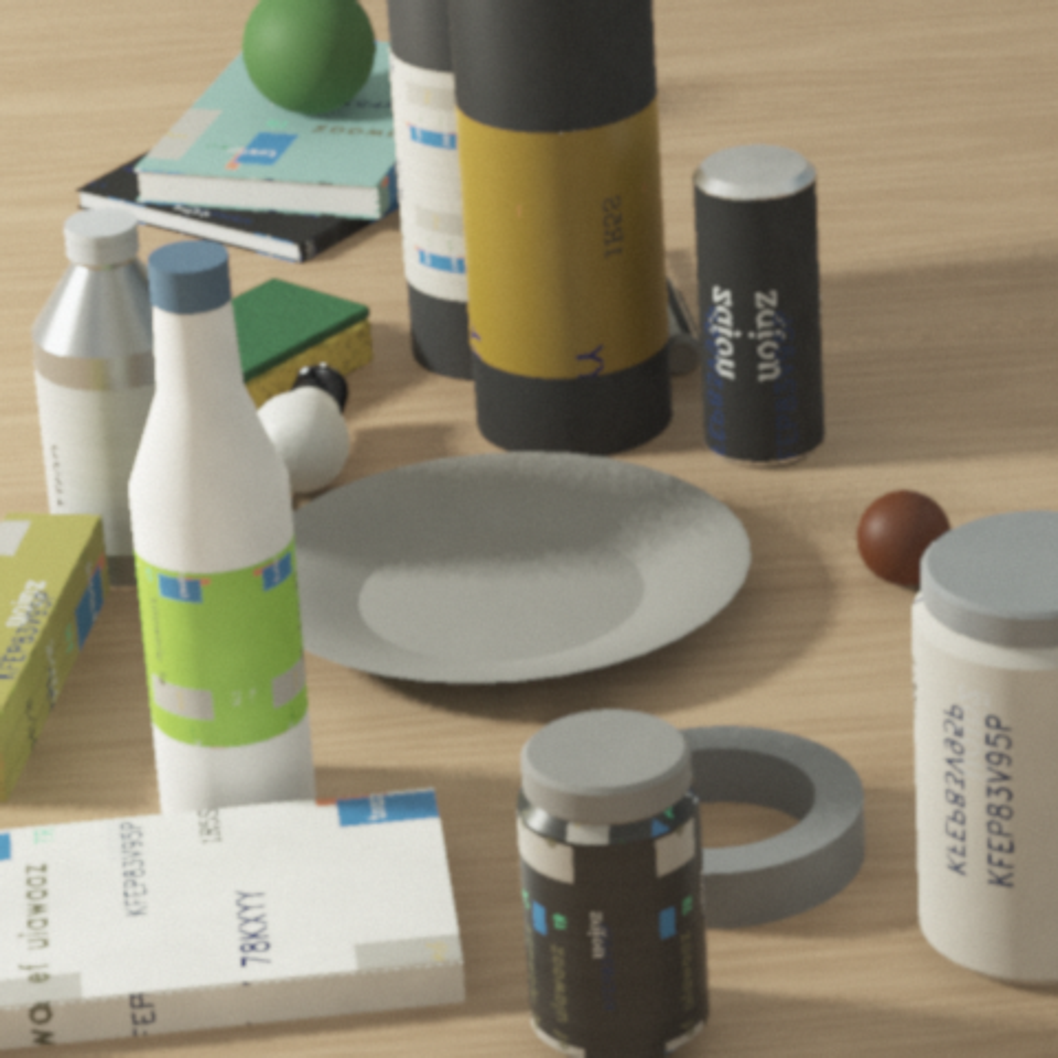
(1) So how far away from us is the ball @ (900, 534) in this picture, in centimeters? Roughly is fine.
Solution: 211 centimeters
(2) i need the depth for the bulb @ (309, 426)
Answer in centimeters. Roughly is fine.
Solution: 221 centimeters
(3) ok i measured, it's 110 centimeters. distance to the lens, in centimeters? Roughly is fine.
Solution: 110 centimeters
